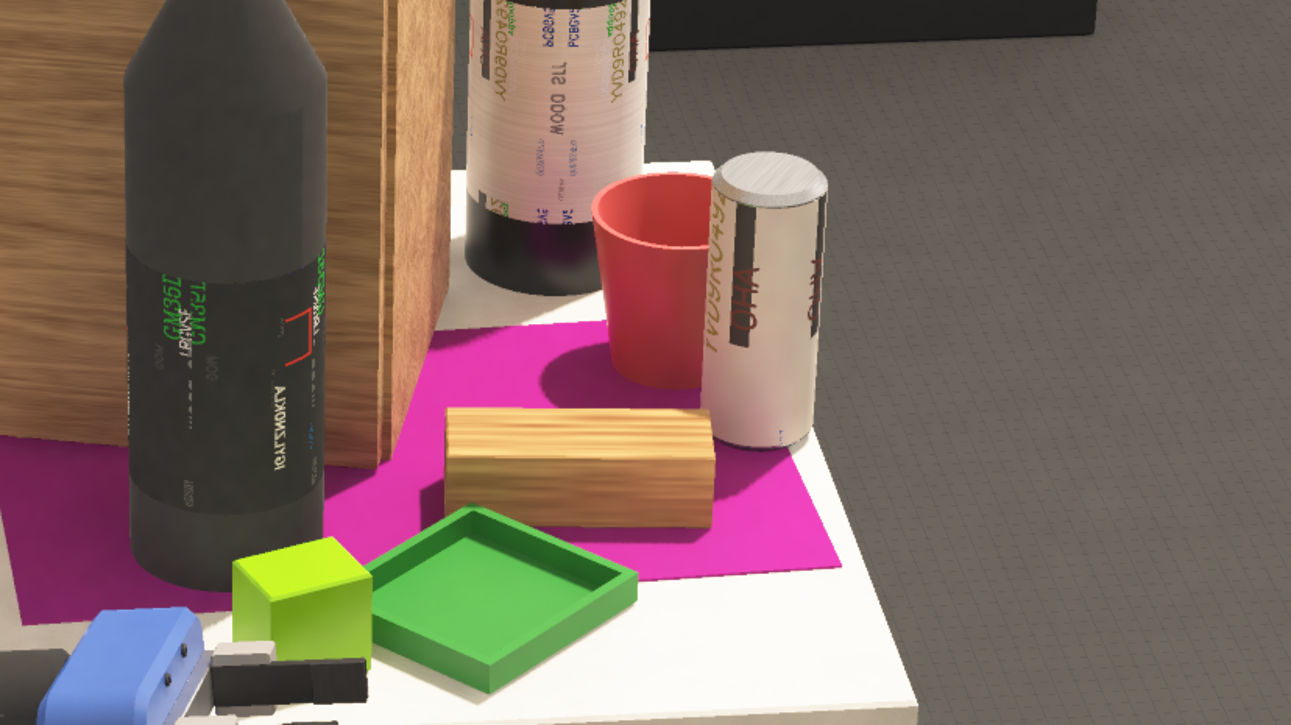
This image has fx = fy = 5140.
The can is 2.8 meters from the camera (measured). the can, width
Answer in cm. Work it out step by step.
Depth = 280.0 cm (as stated)
Endpoints: (707, 299), (819, 304)
Size in pixels = √((819 - 707)² + (304 - 299)²) = 112 px
Physical size = depth × size in pixels / focal length = 280.0 × 112 / 5140 = 6.1 cm
